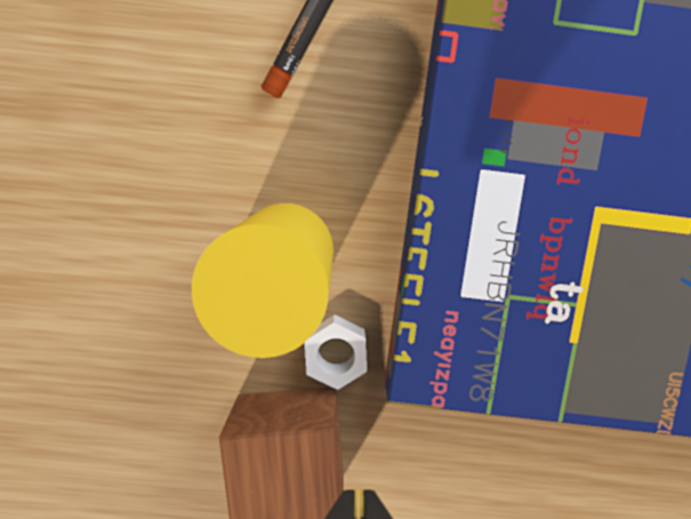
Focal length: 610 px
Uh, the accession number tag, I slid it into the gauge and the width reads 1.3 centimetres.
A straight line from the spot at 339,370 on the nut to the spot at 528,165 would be 11.6 centimetres long.
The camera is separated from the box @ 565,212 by 23.5 centimetres.
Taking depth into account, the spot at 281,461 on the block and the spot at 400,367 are 5.9 centimetres apart.
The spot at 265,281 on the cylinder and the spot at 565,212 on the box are 12.4 centimetres apart.
